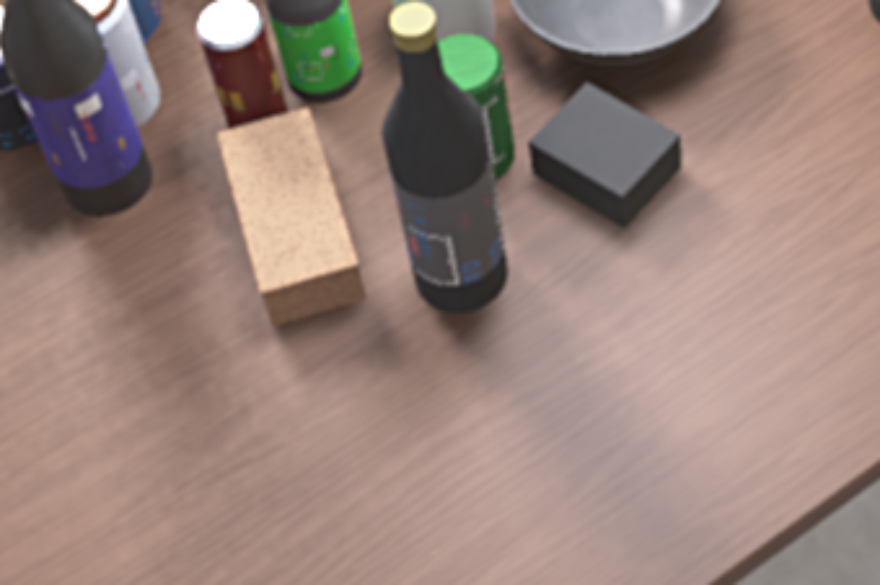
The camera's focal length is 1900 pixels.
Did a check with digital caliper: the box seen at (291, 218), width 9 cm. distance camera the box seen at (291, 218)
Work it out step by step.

Actual span = 9.0 cm (given)
Edge pixels: (244, 230), (339, 201)
Span in the image = √((339 − 244)² + (230 − 201)²) = 99 px
Distance = focal length × actual span ÷ span in the image = 1900 × 9.0 ÷ 99 = 172.7 cm
